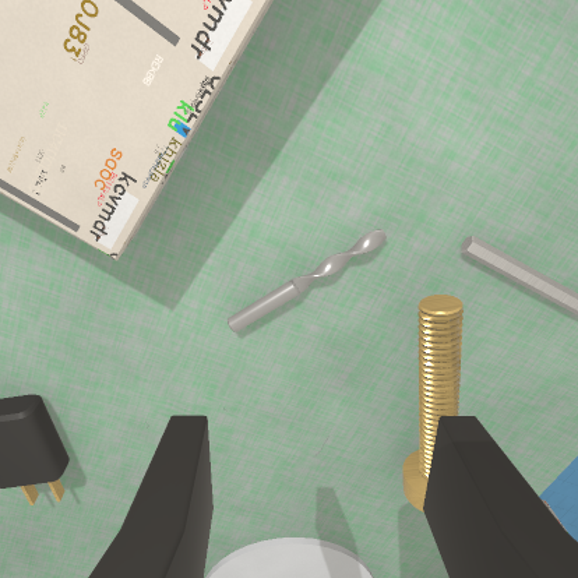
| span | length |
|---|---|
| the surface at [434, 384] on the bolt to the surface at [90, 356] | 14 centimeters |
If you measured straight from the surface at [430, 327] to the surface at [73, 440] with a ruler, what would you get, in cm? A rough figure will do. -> 16 centimeters
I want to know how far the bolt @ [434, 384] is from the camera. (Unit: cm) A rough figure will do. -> 18 centimeters
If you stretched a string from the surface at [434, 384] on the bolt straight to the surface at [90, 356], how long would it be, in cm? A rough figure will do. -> 14 centimeters
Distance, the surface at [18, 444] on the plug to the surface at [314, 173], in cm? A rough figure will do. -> 16 centimeters
